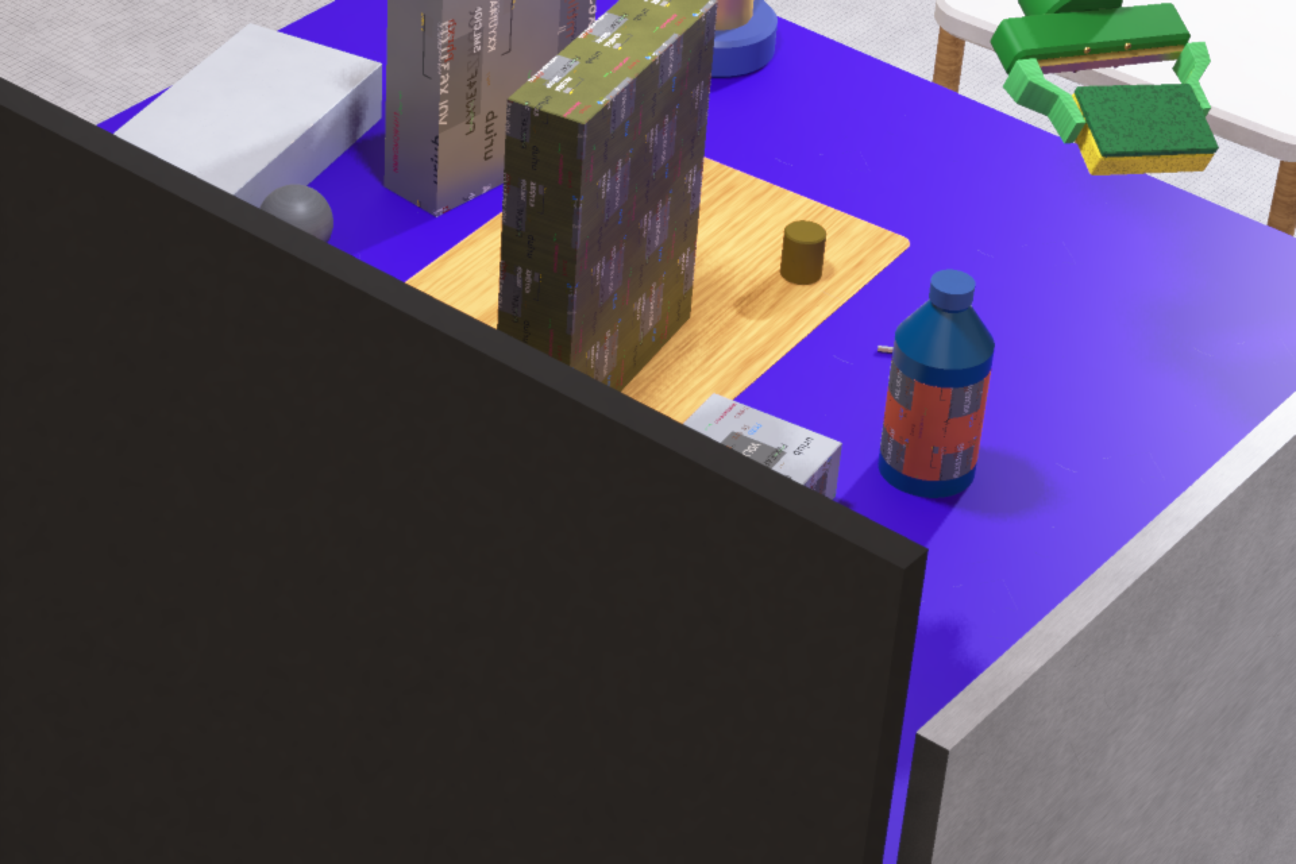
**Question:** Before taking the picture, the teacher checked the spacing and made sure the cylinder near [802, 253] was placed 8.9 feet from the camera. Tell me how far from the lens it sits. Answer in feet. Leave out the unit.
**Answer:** 8.9

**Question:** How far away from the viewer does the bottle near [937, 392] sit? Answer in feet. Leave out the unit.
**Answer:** 8

